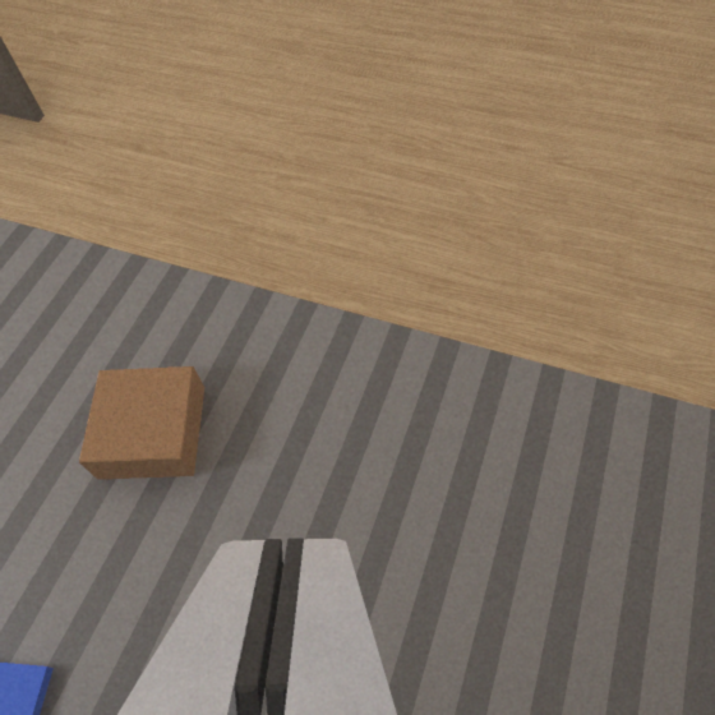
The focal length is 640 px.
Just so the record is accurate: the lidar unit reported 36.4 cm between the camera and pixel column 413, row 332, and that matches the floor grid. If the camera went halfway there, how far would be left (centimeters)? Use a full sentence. It works out to 18.2 cm.
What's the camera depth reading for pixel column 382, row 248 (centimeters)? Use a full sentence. The distance from the camera to pixel column 382, row 248 is 123.3 cm.
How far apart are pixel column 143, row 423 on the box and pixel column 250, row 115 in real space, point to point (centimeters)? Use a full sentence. The 3D distance between pixel column 143, row 423 on the box and pixel column 250, row 115 comes to 129 cm.
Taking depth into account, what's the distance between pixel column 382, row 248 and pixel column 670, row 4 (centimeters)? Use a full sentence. The 3D distance between pixel column 382, row 248 and pixel column 670, row 4 comes to 105.6 cm.
